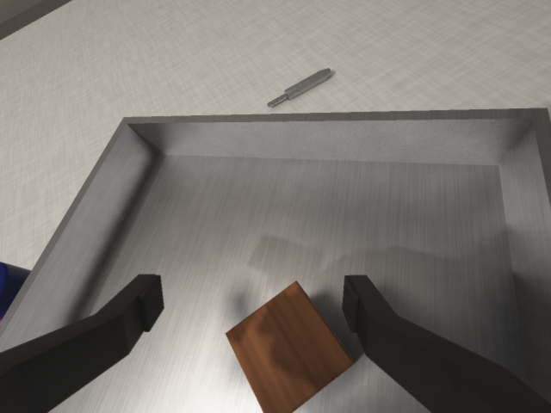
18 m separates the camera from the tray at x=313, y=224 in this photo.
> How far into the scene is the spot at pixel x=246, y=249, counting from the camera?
18 centimetres
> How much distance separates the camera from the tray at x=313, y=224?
I think there's been a mix-up: it looks like 17.6 centimetres, not 18 m.
